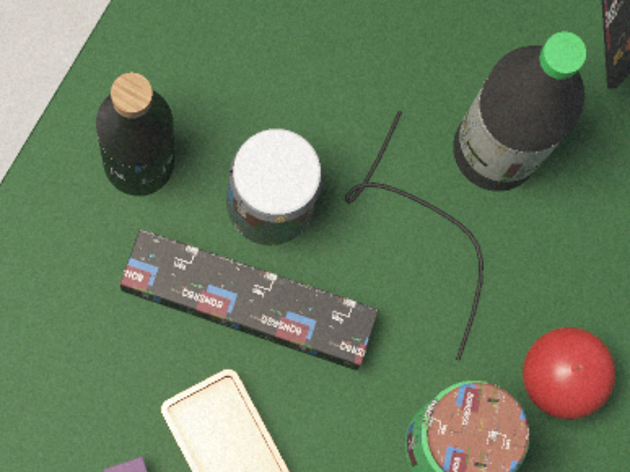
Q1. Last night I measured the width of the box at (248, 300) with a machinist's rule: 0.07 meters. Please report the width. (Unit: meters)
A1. 0.07 meters.

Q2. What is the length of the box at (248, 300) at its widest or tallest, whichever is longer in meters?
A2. Around 0.28 meters.

